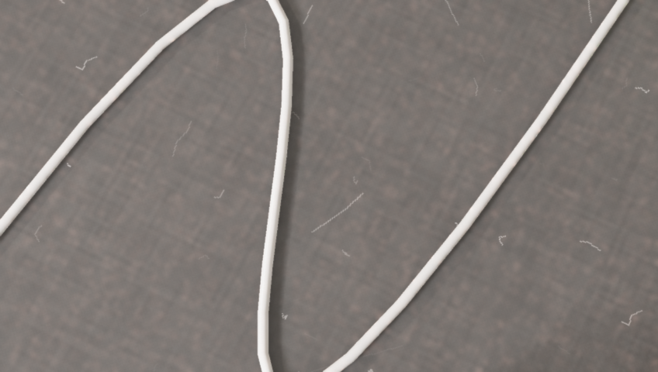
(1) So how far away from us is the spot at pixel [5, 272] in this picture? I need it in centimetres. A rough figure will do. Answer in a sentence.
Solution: The camera sees the spot at pixel [5, 272] at a depth of 65 cm.
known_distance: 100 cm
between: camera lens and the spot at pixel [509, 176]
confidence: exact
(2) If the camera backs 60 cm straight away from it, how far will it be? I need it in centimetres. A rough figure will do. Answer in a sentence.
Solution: Going by the figure you gave, it's 160 cm.
